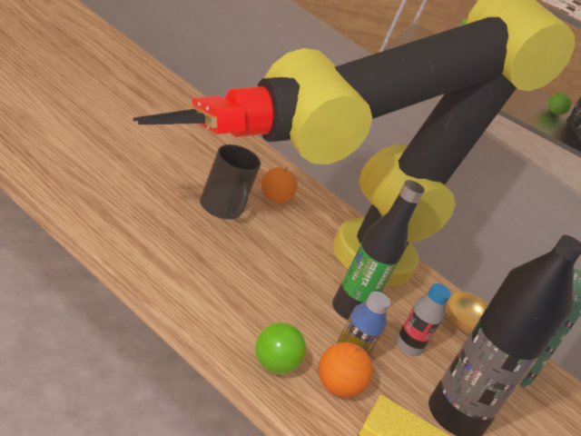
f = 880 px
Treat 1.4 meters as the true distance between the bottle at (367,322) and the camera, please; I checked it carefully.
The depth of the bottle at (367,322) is 1.4 meters.
